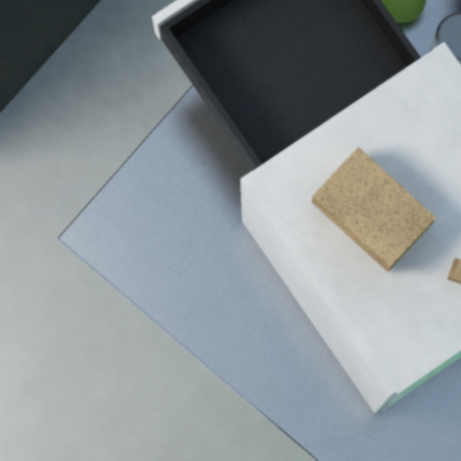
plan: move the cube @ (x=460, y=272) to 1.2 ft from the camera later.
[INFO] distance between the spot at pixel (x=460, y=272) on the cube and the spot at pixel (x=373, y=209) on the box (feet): 0.4
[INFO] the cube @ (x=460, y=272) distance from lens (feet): 9
